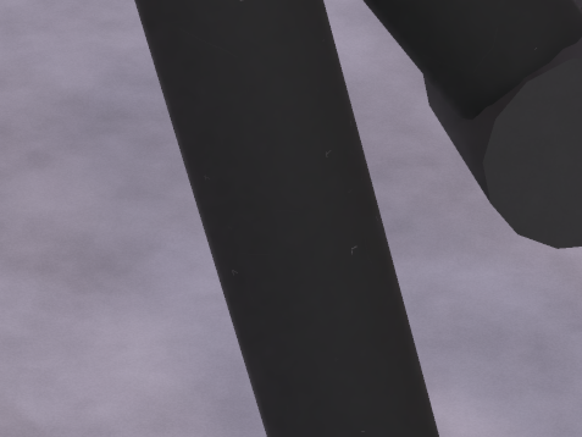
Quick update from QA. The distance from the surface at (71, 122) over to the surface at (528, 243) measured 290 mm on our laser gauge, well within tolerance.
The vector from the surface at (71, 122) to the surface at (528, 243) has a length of 290 mm.
